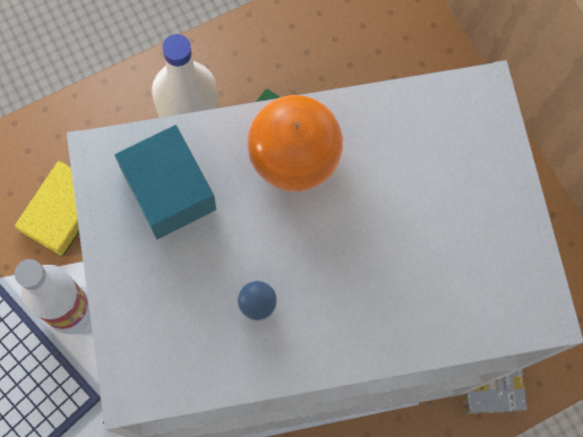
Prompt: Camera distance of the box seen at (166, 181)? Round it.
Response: 74 centimeters

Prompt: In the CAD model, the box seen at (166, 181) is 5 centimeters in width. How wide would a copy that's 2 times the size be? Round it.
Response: 10 centimeters

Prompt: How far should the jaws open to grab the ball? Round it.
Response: 3 centimeters

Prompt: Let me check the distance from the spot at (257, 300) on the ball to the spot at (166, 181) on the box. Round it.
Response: 11 centimeters

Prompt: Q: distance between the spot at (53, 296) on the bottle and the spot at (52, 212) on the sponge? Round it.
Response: 18 centimeters

